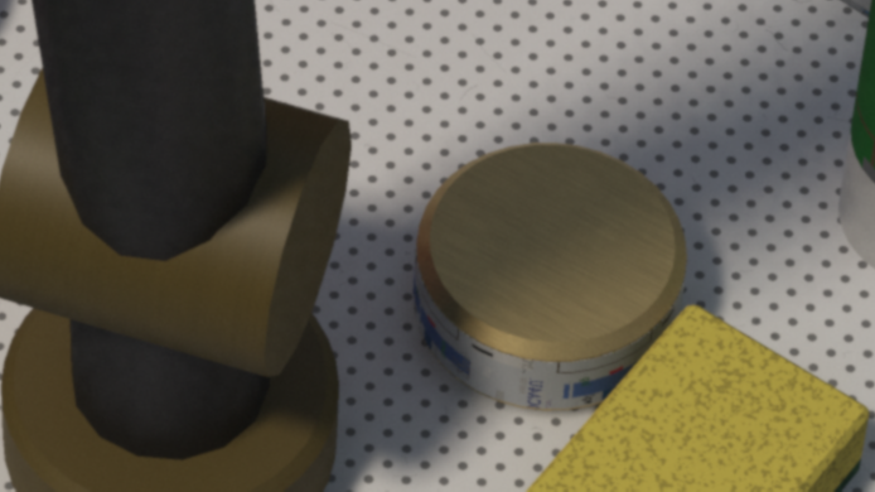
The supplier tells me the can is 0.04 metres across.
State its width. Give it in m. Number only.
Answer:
0.04
